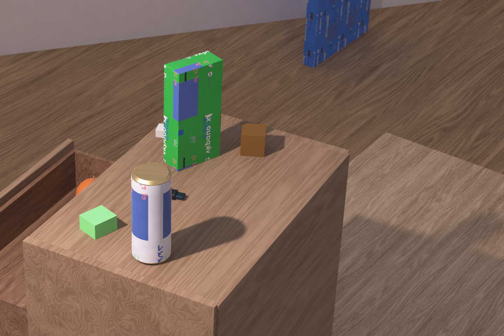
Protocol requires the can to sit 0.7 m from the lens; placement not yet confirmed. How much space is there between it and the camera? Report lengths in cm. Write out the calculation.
Actual span ≈ 5.2 cm
Edge pixels: (131, 213), (171, 213)
Span in pixels = 171 - 131 = 40 px
Focal length ≈ 1250 px
Depth = focal length * actual span / span in pixels = 1250 * 5.2 / 40 = 162.5 cm
